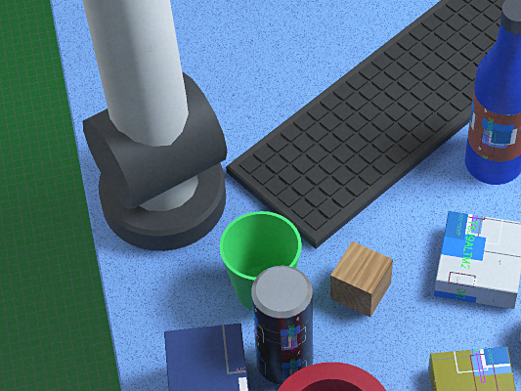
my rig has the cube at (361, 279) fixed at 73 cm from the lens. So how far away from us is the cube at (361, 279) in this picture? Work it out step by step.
Distance = 73.0 cm (given)
So the depth is 73.0 cm.
